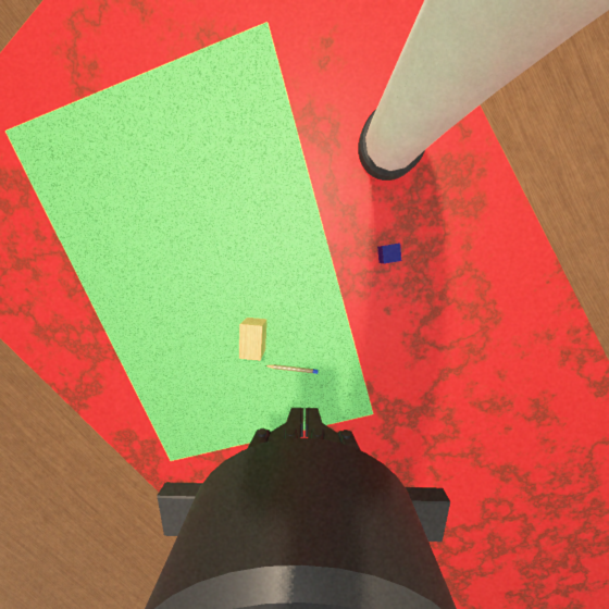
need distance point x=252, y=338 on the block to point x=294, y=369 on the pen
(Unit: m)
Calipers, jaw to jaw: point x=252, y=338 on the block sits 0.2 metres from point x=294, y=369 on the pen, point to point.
0.2 metres
